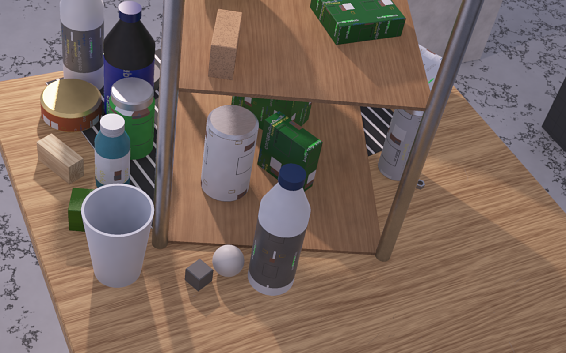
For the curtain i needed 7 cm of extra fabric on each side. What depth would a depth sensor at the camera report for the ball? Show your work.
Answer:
Physical size ≈ 3.9 cm
Endpoints: (212, 260), (244, 260)
Size in pixels = 244 - 212 = 32 px
Focal length ≈ 850 px
Distance from the camera = focal length * physical size / size in pixels = 850 * 3.9 / 32 = 103.6 cm
